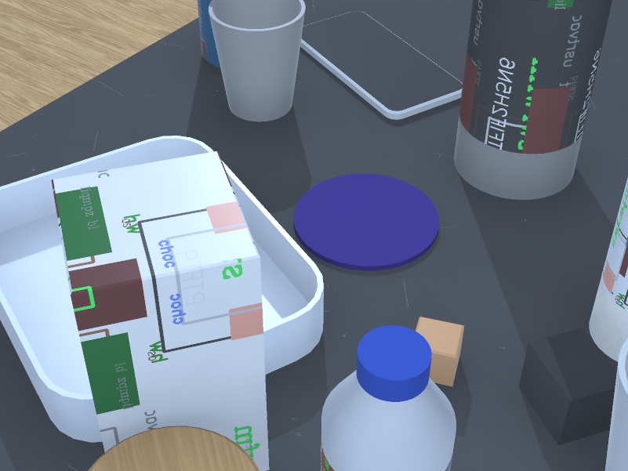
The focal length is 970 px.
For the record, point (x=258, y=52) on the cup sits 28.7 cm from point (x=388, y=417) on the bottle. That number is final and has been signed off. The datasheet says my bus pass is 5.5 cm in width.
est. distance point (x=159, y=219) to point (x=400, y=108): 30.7 cm
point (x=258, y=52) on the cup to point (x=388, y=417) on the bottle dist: 28.7 cm
